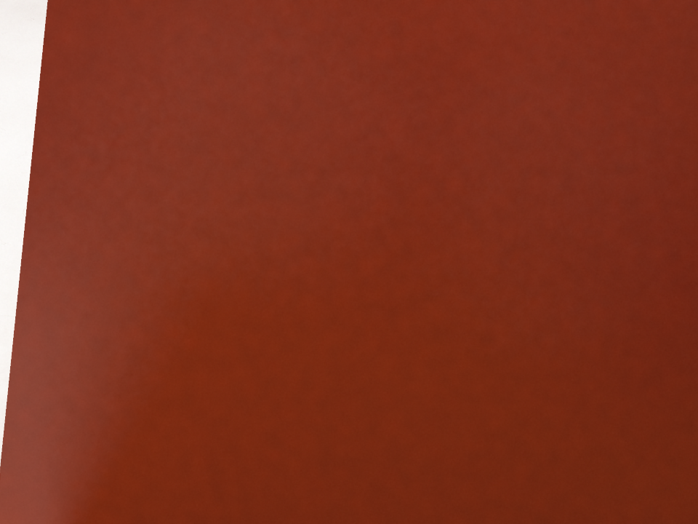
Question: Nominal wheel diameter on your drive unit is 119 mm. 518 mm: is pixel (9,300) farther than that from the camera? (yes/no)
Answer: no

